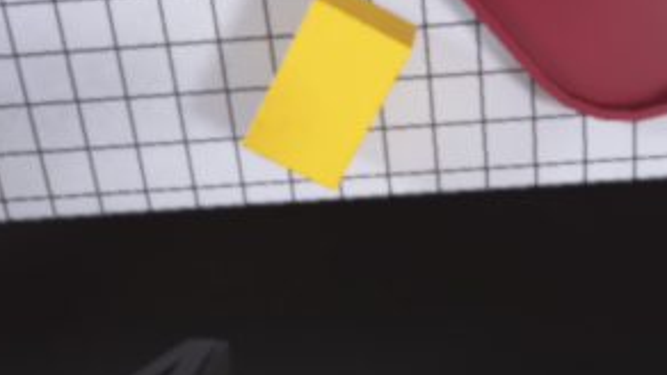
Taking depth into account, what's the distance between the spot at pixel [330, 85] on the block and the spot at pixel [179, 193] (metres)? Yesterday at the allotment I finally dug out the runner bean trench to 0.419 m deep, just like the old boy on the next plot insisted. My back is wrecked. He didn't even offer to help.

0.102

